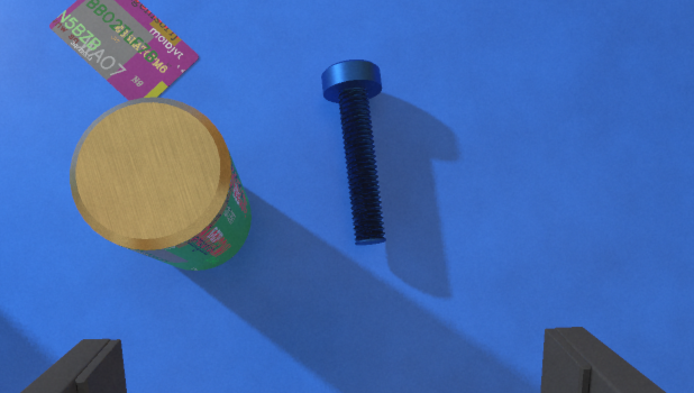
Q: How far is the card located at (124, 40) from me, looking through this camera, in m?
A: 0.357 m.
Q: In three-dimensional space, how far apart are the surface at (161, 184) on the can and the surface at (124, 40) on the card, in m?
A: 0.184 m.
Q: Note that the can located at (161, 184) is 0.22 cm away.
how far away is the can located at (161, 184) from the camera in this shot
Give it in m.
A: 0.22 cm can't be right. It looks like about 0.219 m.
